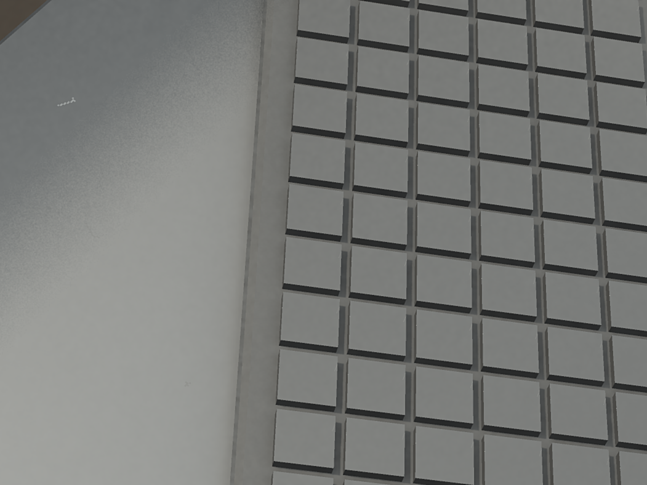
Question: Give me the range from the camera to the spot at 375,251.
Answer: approx. 569 millimetres

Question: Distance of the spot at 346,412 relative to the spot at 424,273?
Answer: approx. 52 millimetres

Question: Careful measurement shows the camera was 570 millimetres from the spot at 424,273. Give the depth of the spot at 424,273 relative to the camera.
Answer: 570 millimetres

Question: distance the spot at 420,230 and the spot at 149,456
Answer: approx. 105 millimetres

